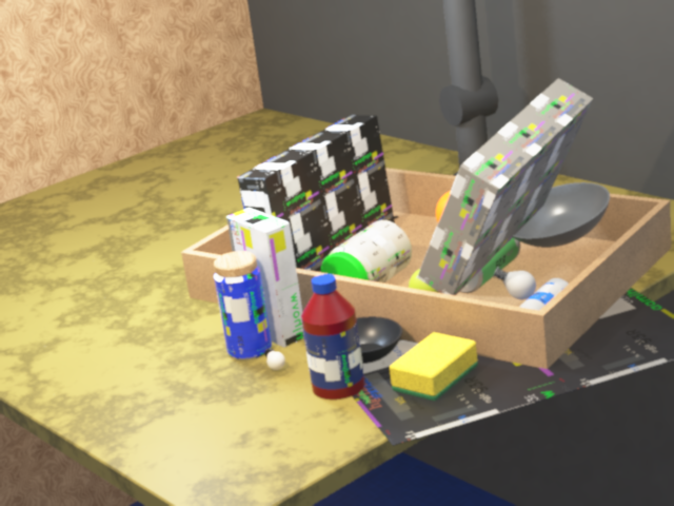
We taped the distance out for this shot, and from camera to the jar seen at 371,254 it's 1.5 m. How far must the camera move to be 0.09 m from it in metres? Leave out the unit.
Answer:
1.41
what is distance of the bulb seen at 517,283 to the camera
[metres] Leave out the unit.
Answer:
1.39
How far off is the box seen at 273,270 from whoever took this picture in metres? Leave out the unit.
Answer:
1.4
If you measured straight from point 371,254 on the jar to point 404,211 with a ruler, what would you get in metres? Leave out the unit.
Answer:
0.26
